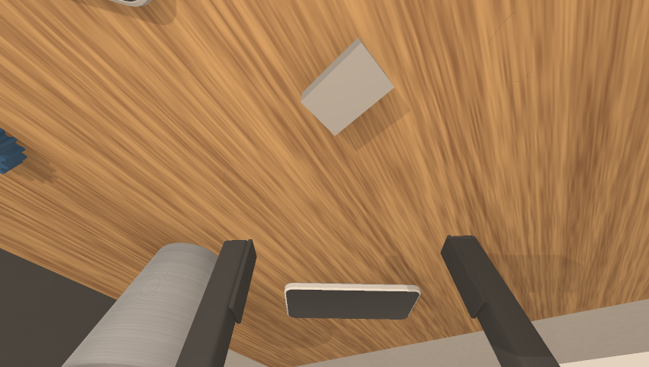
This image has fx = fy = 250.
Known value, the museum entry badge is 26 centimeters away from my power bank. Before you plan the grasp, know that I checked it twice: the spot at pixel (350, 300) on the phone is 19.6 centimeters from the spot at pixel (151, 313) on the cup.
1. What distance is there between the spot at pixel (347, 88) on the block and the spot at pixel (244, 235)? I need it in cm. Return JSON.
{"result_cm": 16.3}
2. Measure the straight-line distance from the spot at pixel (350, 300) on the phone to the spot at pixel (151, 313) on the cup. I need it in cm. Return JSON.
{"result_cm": 19.6}
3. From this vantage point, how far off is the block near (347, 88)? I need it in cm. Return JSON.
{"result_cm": 13.2}
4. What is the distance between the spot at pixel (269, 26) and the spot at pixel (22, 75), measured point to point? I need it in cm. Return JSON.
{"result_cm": 14.5}
